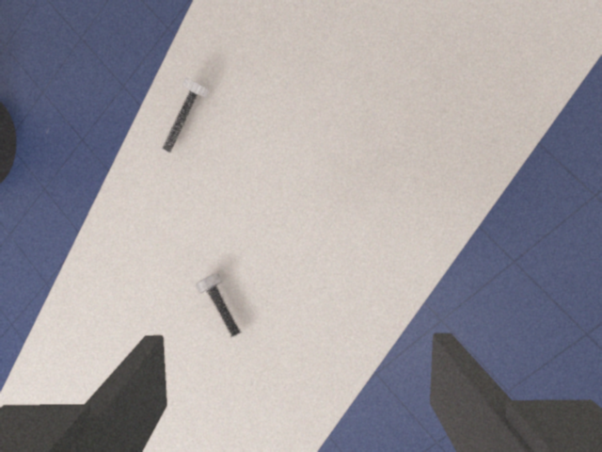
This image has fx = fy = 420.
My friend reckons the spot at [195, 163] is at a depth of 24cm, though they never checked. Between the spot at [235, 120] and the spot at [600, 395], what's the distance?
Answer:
29.6cm
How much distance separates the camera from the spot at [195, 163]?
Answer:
32.3cm
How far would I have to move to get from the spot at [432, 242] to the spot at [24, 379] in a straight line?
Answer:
37.8cm
